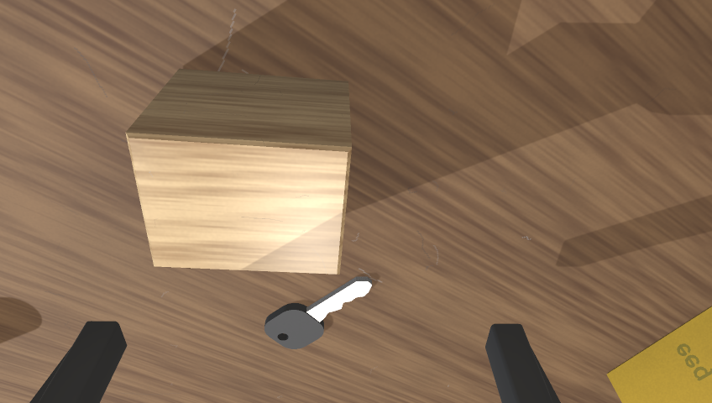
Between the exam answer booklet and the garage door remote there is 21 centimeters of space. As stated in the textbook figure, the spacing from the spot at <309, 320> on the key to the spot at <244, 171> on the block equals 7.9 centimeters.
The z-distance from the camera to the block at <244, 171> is 8.1 centimeters.
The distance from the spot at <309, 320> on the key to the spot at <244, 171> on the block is 7.9 centimeters.
